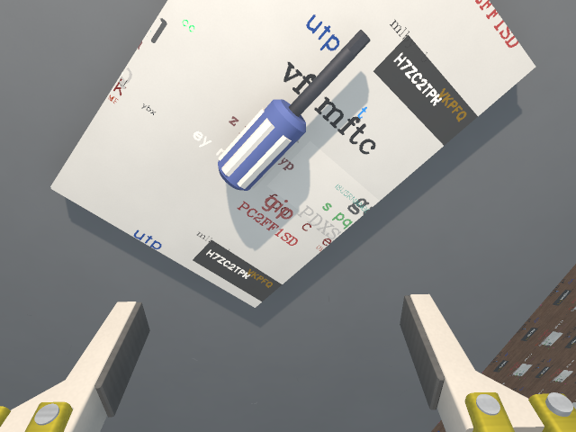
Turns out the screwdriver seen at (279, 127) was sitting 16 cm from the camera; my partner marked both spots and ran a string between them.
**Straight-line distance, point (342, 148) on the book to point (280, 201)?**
4.4 cm

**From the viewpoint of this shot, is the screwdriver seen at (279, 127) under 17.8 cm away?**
yes

